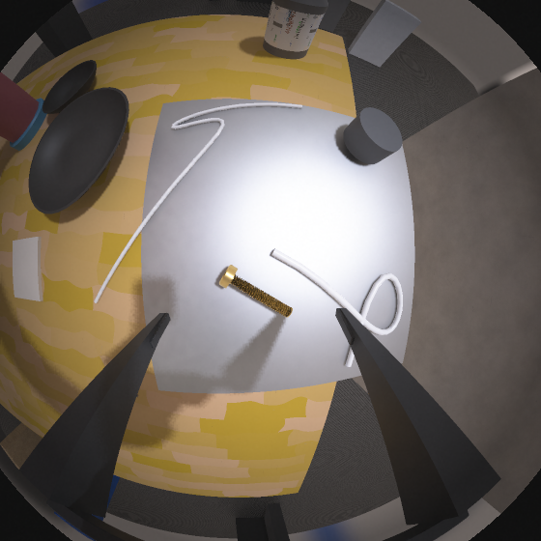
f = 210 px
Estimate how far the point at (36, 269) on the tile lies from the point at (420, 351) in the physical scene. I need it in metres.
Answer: About 0.725 m.
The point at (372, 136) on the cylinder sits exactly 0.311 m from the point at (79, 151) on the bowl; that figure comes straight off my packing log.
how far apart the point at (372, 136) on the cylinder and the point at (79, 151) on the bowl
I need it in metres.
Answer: 0.311 m.
